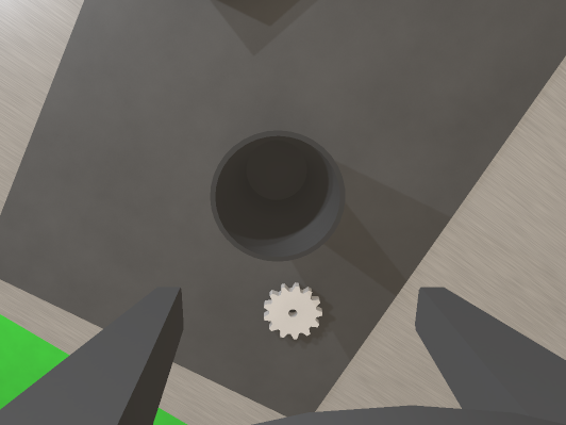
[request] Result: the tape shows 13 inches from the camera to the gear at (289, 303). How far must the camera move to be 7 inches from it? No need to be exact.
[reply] 6 inches.
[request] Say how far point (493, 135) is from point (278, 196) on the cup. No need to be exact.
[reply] About 7 inches.
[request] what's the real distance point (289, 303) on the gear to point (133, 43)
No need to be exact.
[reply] About 9 inches.
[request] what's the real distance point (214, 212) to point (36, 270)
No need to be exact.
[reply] About 8 inches.
